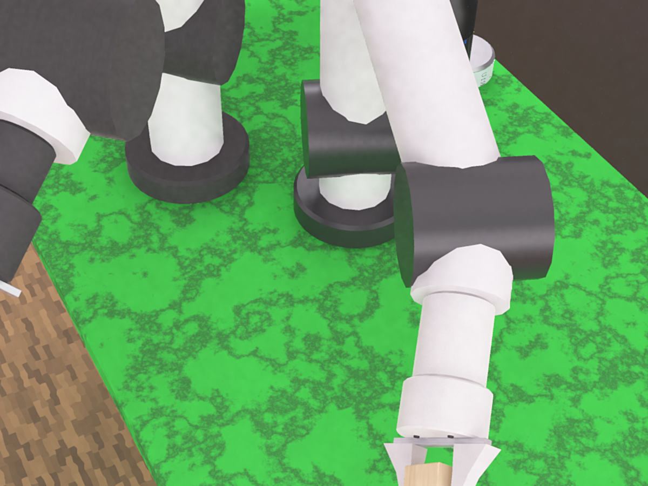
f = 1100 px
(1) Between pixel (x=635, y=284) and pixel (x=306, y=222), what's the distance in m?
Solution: Roughly 0.361m
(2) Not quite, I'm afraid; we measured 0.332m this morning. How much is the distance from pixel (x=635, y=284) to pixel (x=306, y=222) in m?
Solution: 0.332m
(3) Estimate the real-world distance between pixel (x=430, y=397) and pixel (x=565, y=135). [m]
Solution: Roughly 0.564m
